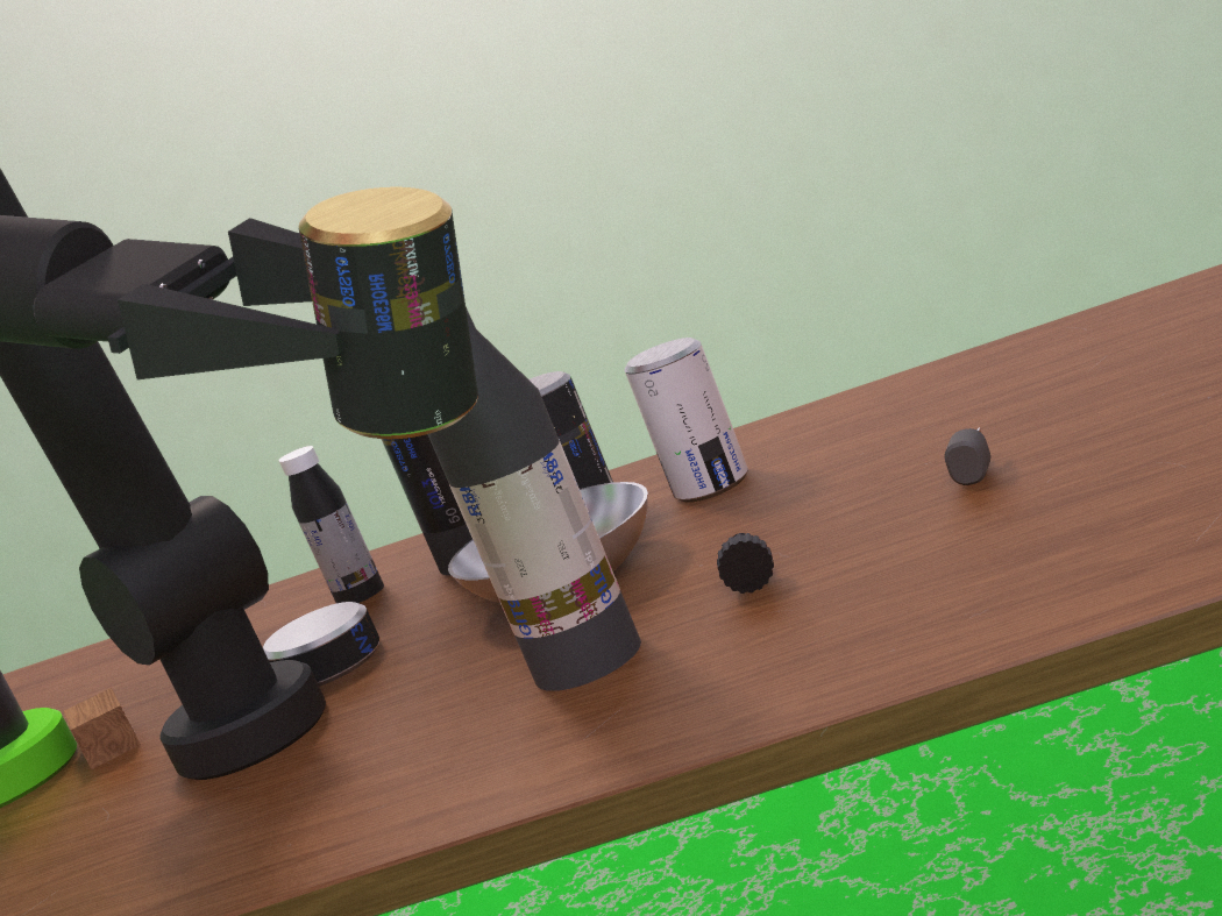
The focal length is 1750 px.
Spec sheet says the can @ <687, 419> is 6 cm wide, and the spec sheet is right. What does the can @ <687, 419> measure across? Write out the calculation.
Actual size ≈ 6.0 cm (your figure)
There's nothing to calculate: the width is 6.0 cm.
